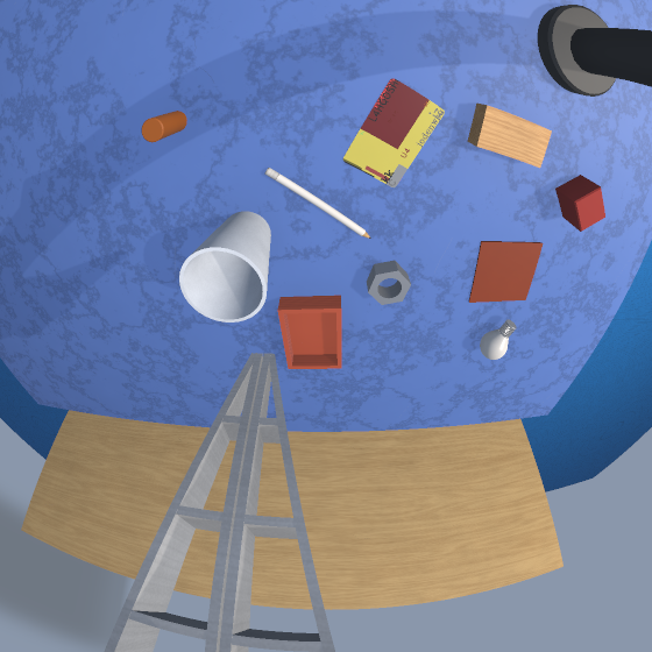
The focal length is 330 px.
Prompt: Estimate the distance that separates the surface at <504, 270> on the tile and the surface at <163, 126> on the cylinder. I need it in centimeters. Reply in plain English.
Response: ~35.6 cm

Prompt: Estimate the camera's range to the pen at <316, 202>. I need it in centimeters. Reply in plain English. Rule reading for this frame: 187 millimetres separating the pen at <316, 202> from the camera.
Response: Using the given value, 18.7 cm.

